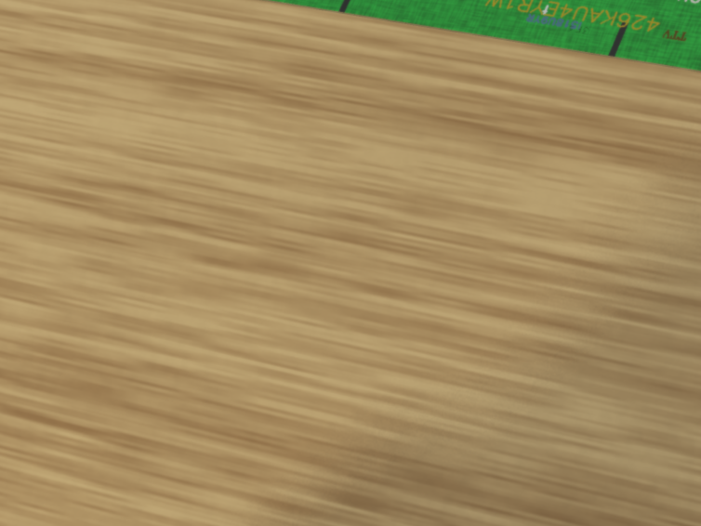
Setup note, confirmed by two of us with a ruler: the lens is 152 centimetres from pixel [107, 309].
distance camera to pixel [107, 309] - 152 centimetres
